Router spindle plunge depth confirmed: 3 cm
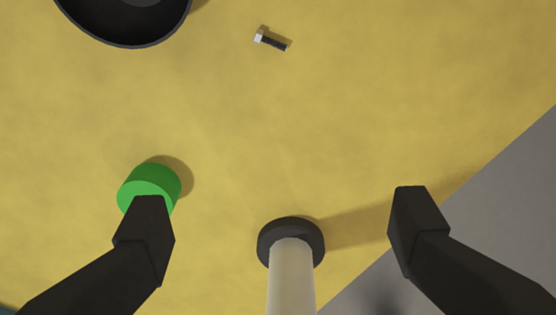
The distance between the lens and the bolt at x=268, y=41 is 32.3 cm.
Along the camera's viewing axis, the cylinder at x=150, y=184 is 37.7 cm out.
